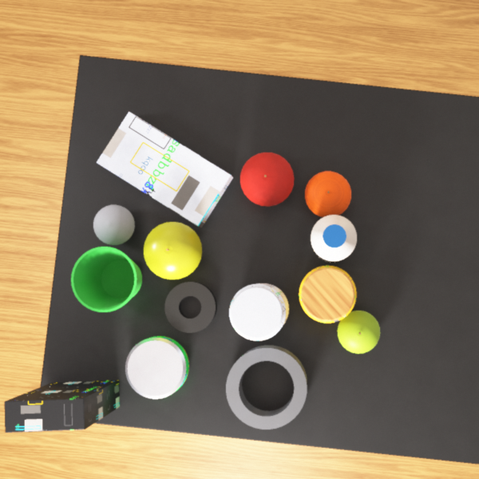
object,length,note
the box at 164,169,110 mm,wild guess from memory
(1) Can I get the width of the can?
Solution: 88 mm.
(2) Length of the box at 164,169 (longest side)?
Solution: 175 mm.
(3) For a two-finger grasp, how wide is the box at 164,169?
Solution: 85 mm.
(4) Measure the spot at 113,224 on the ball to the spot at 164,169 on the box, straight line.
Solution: 105 mm.
